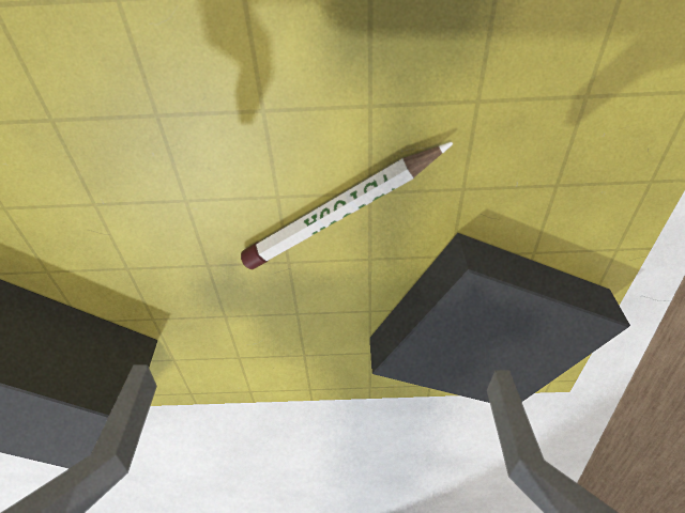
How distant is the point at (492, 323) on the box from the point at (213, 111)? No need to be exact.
approx. 0.14 m
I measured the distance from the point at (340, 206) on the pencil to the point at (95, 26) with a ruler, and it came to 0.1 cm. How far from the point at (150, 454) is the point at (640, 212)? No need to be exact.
approx. 0.35 m
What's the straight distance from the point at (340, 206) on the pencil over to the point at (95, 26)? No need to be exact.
About 0.1 m, going by the photo. Is 0.1 cm a typo?
